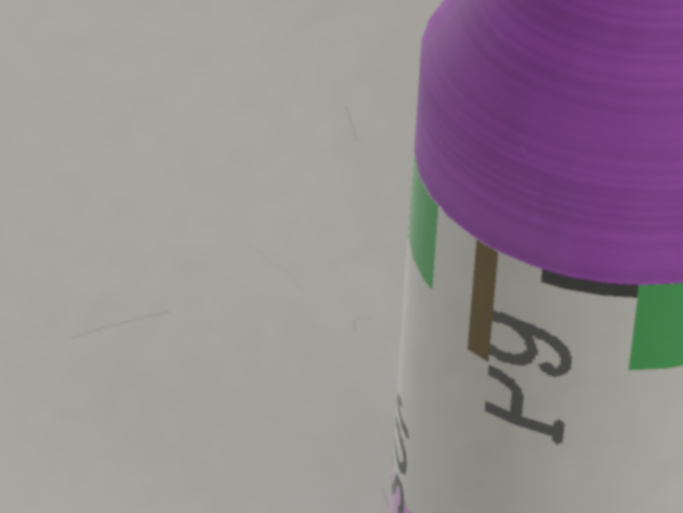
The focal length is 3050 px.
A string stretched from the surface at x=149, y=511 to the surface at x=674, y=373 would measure 13.9 cm.
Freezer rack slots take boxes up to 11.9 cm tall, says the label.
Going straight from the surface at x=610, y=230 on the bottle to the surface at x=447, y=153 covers 2.9 cm.
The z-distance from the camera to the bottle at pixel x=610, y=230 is 46.4 cm.
